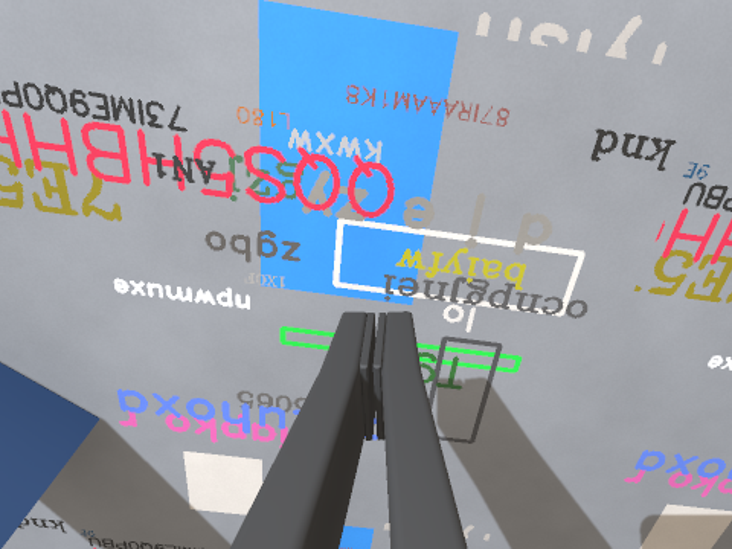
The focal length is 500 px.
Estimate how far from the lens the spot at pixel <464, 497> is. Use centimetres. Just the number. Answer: 21
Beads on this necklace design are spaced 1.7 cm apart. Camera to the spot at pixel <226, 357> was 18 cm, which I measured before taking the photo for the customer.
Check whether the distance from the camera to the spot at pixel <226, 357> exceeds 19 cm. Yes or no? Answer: No.
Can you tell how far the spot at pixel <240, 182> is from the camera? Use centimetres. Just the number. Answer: 15
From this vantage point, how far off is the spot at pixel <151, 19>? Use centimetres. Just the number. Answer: 13
